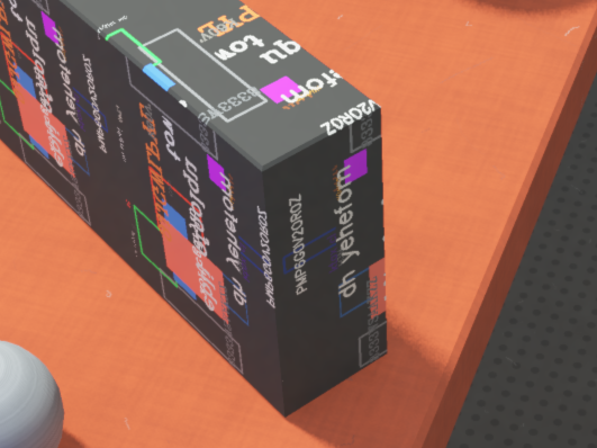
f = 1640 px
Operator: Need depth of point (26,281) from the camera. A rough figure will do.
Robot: 49 cm
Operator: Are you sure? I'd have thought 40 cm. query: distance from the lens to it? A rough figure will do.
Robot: 49 cm
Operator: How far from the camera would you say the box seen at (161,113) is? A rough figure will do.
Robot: 41 cm
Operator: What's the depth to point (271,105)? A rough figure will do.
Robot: 40 cm
